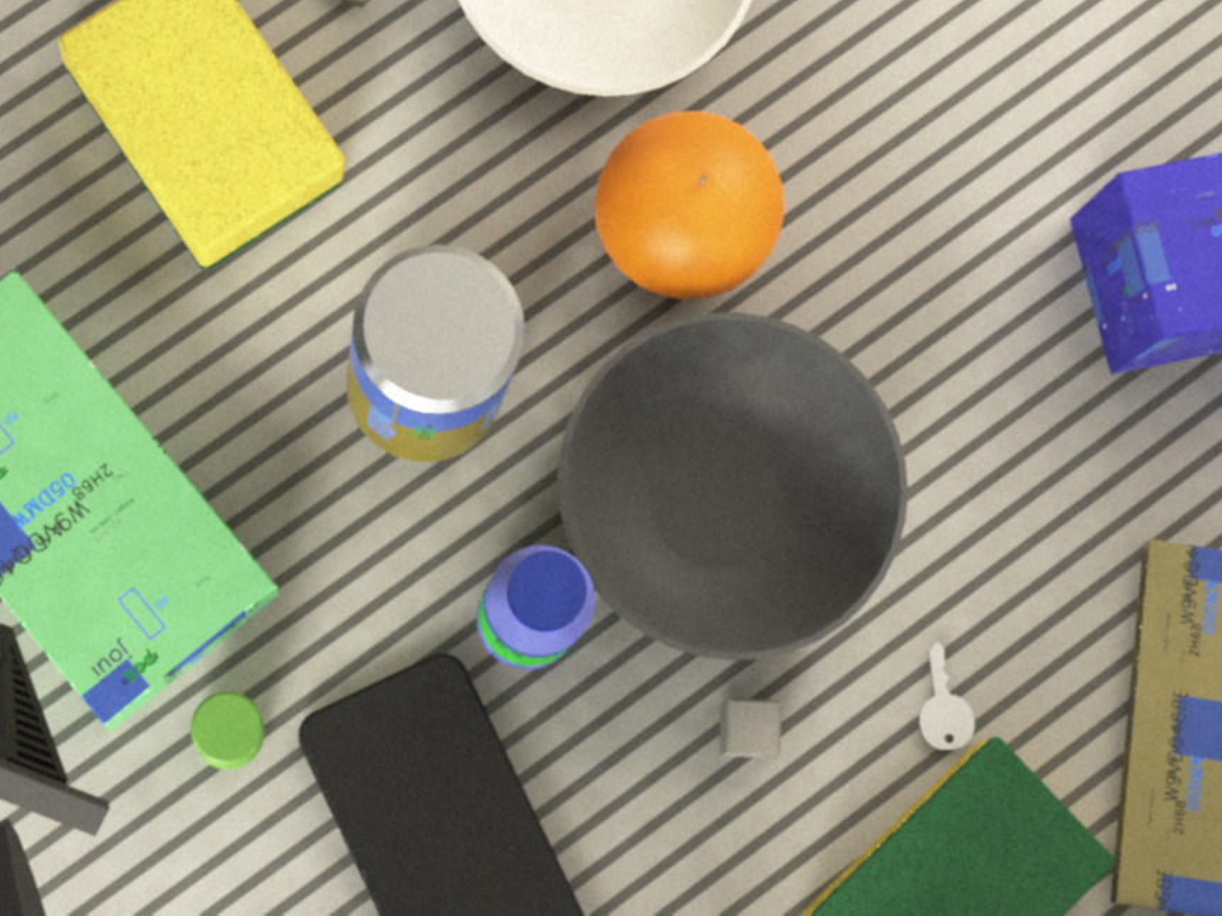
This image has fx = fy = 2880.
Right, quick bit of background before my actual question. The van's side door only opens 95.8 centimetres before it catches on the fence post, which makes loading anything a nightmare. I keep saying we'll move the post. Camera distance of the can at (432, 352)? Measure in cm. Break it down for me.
Real size ≈ 6.4 cm
Opposite edges: (350, 344), (517, 363)
Apparent size = sqrt((517 - 350)^2 + (363 - 344)^2) = 168 px
Depth = focal length * real size / apparent size = 2880 * 6.4 / 168 = 109.7 cm
